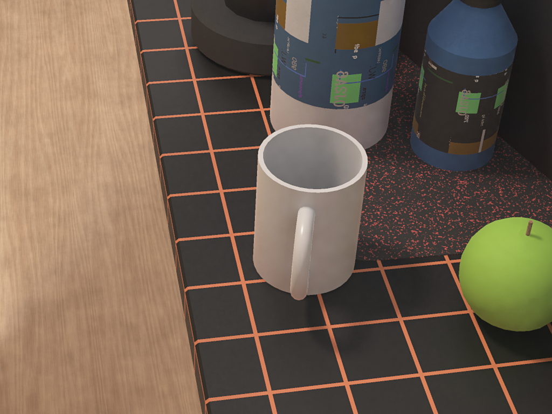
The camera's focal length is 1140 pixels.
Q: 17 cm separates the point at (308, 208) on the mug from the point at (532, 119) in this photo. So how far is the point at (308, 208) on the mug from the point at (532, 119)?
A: 17 cm.
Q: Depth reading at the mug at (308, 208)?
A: Around 49.5 cm.
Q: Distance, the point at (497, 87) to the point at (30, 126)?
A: Around 121.2 cm.
